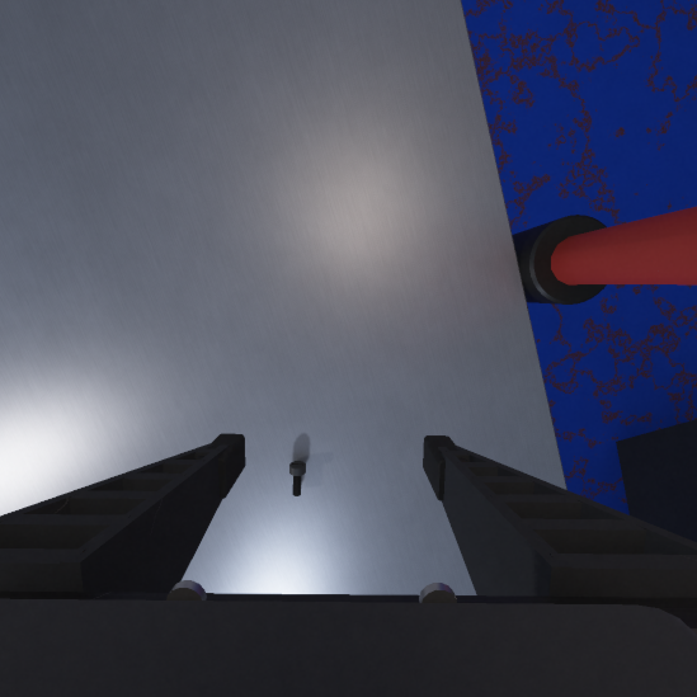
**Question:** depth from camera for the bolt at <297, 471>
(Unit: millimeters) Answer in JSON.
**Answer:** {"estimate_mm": 388}

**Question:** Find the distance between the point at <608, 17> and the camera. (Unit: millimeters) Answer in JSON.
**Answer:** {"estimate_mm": 1006}

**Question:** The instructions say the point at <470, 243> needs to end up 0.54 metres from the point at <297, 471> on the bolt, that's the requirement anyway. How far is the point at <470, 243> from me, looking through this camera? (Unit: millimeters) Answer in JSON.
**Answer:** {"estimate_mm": 368}

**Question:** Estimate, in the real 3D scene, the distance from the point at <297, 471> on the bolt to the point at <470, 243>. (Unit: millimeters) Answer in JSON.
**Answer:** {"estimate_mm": 314}

